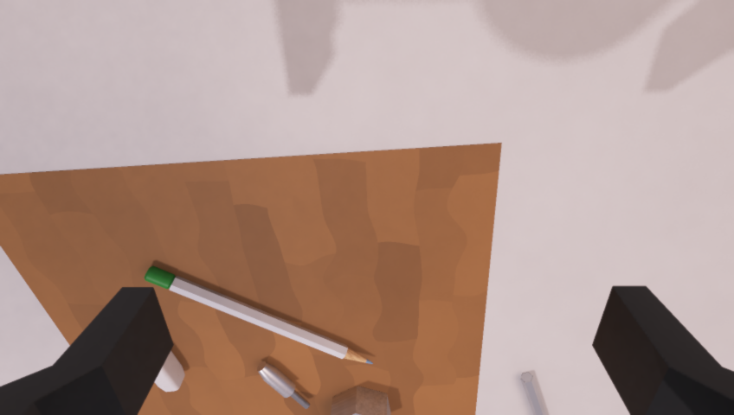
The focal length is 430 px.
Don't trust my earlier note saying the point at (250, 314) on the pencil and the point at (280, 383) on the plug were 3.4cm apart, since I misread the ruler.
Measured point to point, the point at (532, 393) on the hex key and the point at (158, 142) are 22.5cm apart.
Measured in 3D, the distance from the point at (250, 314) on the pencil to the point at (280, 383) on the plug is 5.3cm.
